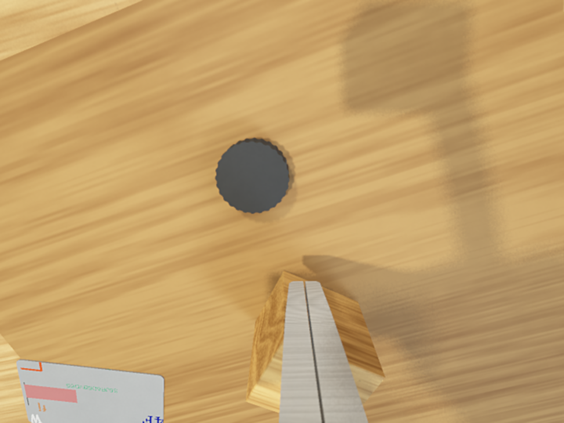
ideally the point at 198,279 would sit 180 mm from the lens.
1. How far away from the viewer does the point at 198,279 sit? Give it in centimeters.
15.9 centimeters
